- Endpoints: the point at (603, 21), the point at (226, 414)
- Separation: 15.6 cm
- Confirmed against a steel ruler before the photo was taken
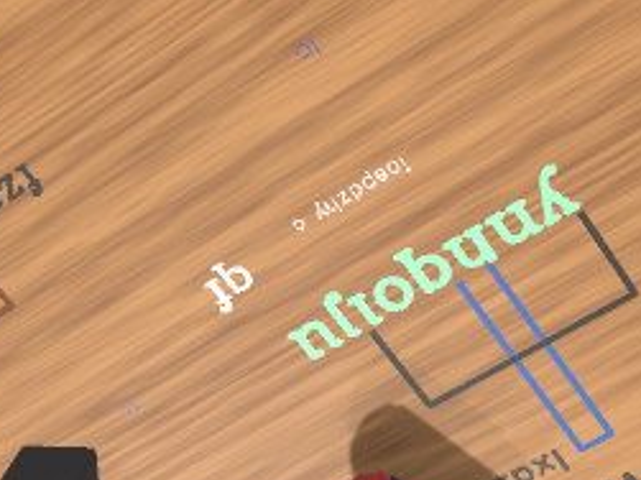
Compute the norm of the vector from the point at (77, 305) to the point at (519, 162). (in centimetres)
12.9
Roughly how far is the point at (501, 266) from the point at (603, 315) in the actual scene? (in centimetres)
3.2
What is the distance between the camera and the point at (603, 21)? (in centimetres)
26.9
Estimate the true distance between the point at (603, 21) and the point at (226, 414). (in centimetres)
15.6
